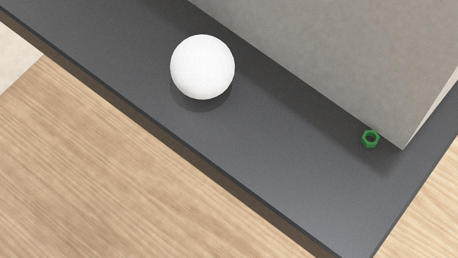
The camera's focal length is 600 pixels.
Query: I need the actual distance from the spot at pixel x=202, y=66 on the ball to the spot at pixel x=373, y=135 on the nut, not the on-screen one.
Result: 0.113 meters
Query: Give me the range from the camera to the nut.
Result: 0.369 meters
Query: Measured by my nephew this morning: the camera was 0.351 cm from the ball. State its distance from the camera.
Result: About 0.351 meters, going by the photo. Is 0.351 cm a typo?
